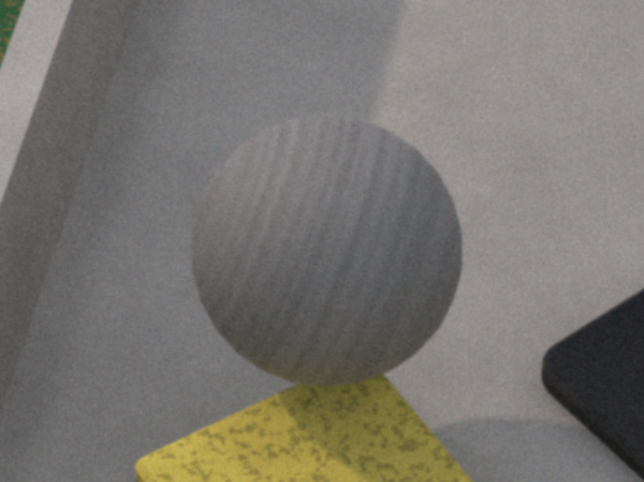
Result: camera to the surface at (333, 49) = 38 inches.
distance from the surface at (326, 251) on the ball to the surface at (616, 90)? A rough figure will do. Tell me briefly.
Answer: 7 inches
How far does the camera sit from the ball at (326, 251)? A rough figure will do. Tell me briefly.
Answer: 32 inches.
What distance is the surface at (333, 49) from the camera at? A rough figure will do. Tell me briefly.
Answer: You said it's 38 inches.
